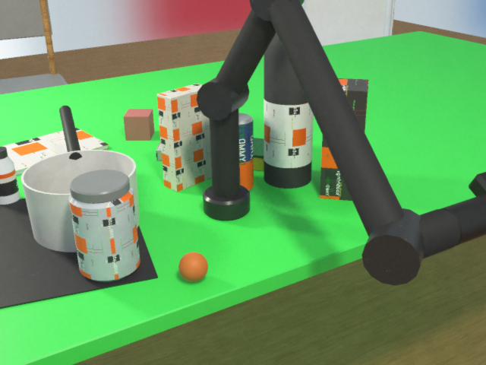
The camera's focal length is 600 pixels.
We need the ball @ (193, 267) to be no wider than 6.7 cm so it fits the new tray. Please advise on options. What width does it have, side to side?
3.8 cm
